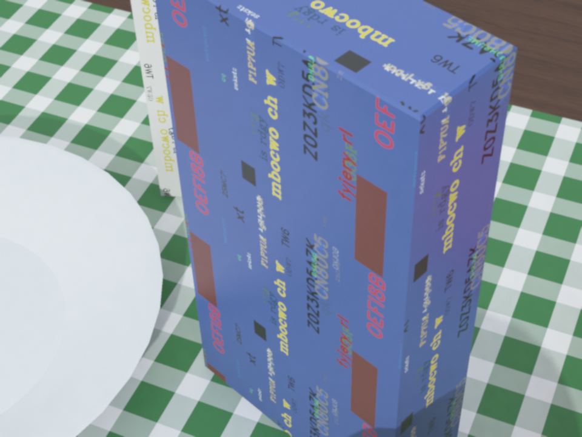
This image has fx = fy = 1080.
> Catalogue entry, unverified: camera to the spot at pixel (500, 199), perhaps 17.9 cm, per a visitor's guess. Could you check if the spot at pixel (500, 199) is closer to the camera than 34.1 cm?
no
